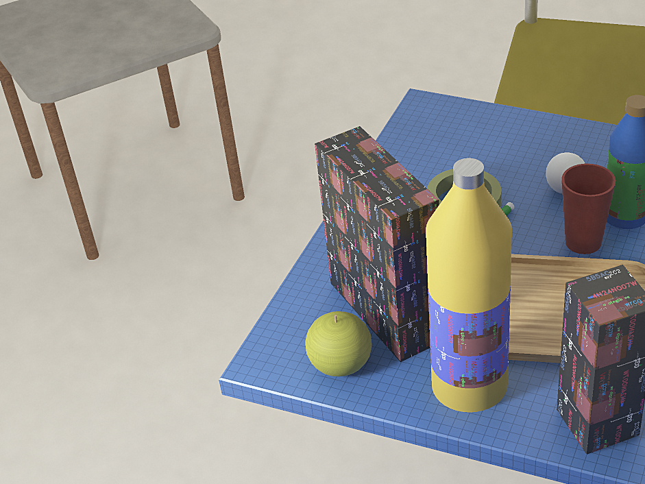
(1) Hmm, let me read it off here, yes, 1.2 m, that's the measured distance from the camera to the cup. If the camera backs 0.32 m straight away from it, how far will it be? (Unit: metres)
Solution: 1.52 m
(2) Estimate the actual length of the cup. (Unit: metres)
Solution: 0.095 m
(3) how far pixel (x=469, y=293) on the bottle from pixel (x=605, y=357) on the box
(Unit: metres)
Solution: 0.126 m
